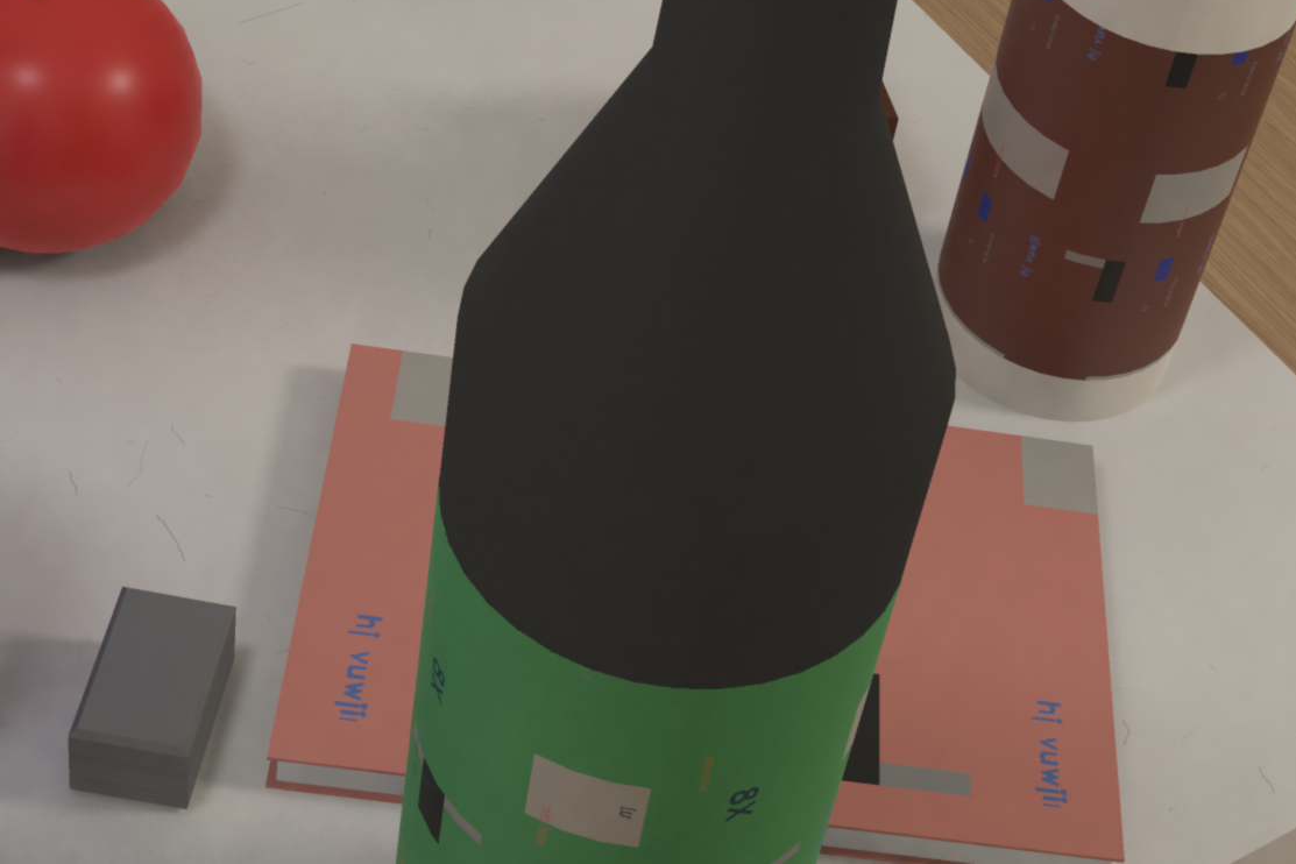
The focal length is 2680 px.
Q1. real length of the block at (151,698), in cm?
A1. 4.3 cm

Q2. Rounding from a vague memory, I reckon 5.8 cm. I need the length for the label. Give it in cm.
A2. 4.3 cm

